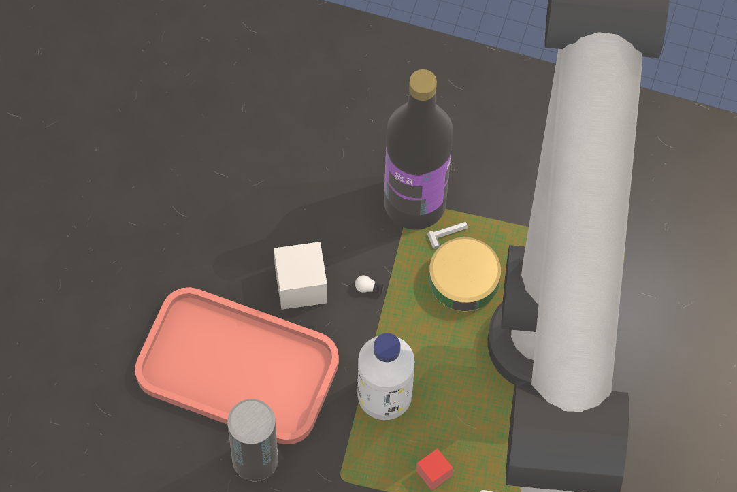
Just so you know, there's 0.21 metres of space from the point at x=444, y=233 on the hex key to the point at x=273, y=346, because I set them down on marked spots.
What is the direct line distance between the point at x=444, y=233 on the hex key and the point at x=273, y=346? 0.21 metres
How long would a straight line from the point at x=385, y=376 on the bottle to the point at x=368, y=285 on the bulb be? ~0.16 metres
